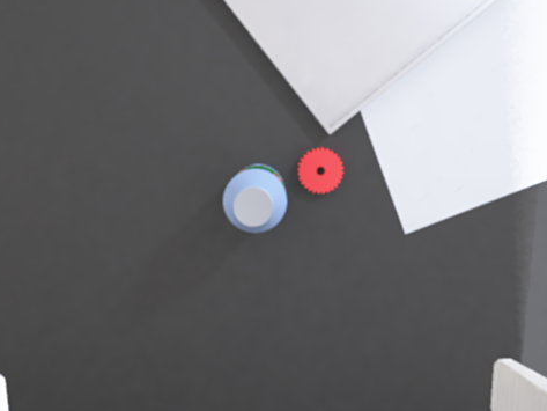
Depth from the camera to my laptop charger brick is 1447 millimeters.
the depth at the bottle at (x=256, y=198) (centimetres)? The bottle at (x=256, y=198) sits about 37 cm away.
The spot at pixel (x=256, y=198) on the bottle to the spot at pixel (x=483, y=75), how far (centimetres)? Around 26 cm.
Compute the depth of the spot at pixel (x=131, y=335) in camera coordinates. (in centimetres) Its depth is about 49.9 cm.
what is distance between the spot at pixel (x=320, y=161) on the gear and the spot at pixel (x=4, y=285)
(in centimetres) Roughly 34.1 cm in a straight line.
